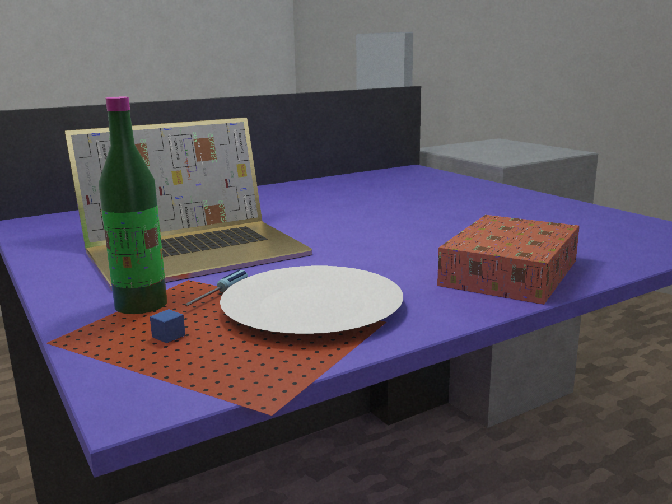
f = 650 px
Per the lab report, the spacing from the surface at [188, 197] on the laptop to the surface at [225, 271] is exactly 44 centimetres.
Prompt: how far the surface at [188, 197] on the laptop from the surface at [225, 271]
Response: Straight line: 44 centimetres.

